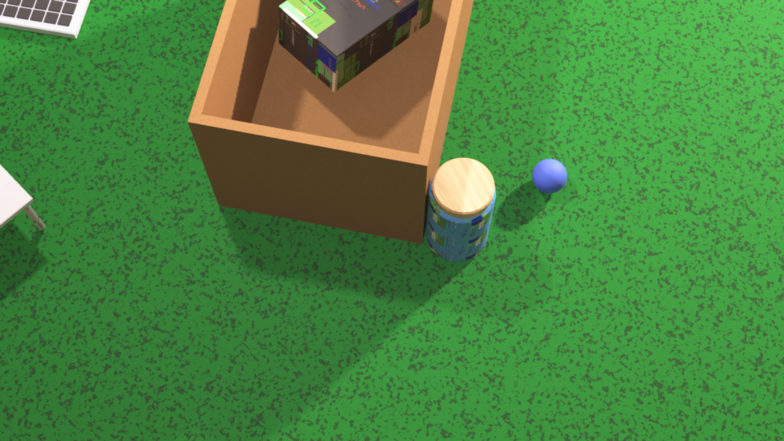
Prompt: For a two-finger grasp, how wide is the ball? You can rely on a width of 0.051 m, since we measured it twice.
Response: 0.051 m

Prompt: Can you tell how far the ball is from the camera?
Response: It's 1.622 m away.

